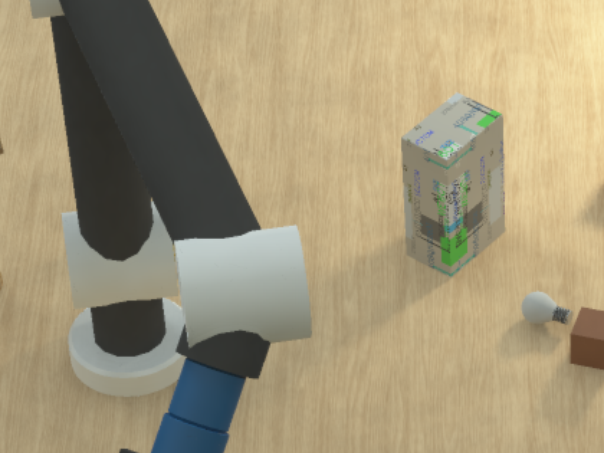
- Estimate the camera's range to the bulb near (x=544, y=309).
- ~3.45 m.
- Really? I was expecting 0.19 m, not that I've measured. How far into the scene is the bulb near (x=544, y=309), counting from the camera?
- ~3.45 m.
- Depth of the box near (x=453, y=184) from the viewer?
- ~3.45 m.
